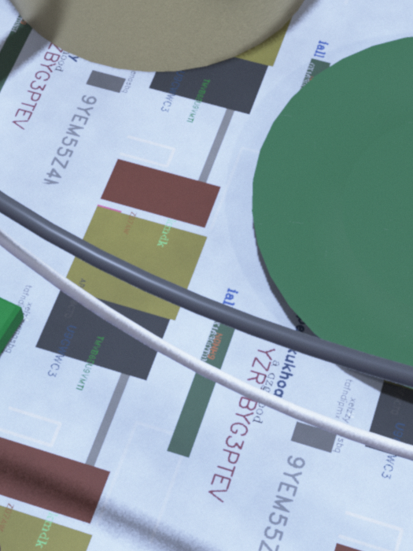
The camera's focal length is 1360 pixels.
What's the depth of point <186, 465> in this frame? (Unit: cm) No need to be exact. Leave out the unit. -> 65
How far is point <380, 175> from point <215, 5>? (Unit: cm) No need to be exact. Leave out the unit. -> 13
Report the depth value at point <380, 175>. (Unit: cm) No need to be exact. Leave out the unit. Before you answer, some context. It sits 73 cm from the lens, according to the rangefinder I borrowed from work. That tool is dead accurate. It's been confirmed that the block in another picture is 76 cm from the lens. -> 73
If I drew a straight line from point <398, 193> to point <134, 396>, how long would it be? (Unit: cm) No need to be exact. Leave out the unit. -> 18
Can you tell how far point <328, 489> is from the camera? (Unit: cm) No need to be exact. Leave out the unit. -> 65
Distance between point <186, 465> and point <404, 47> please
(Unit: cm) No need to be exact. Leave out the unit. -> 27
